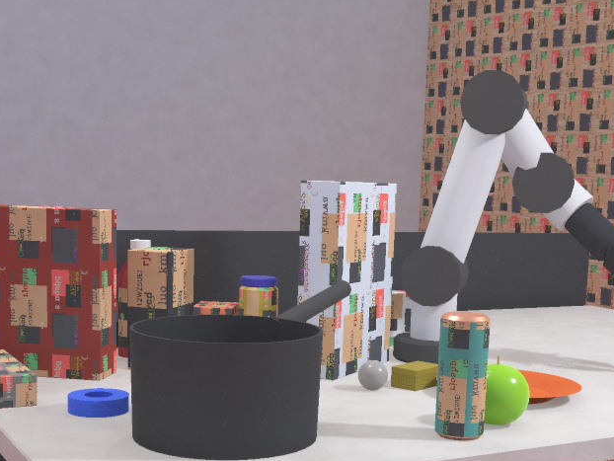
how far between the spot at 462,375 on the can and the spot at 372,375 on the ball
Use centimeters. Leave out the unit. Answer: 24.9
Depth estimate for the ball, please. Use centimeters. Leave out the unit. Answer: 127.9
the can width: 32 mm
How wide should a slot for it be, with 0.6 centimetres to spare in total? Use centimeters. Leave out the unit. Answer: 3.8
